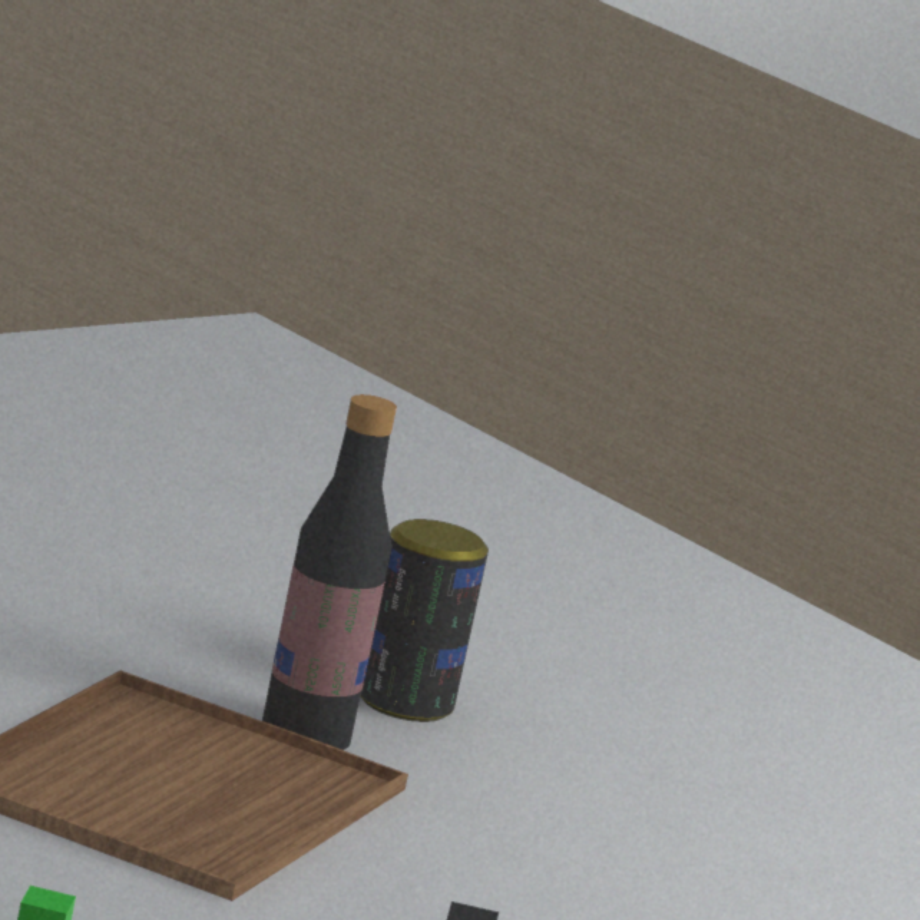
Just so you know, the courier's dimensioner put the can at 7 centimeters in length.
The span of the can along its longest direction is 7 centimeters.
